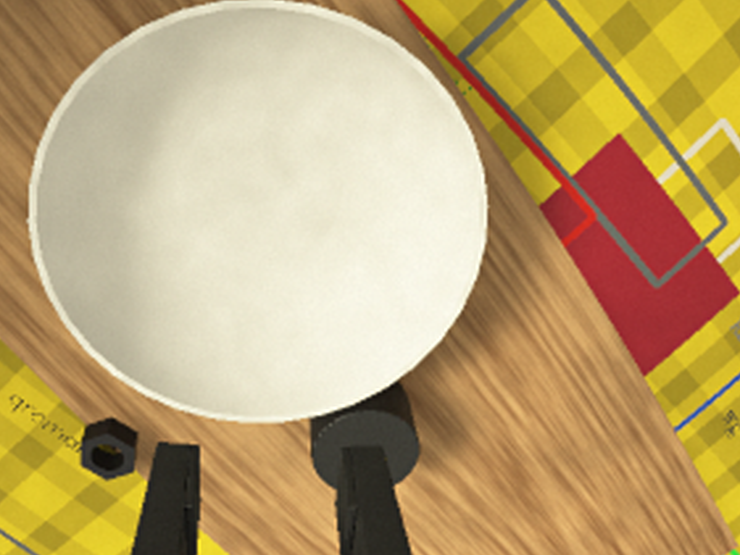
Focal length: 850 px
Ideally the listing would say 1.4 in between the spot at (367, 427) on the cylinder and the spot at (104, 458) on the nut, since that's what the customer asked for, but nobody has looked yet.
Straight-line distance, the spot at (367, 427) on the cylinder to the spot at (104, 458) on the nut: 5.2 in.
